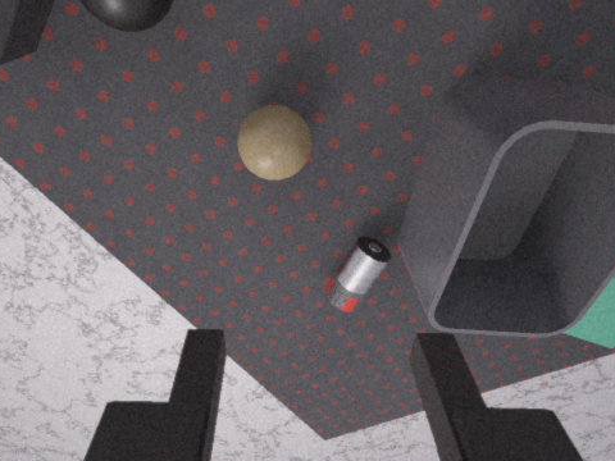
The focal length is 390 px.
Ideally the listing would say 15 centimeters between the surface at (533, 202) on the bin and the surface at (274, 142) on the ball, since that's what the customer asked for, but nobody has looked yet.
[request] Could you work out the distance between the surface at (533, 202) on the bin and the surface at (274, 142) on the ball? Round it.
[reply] approximately 18 centimeters
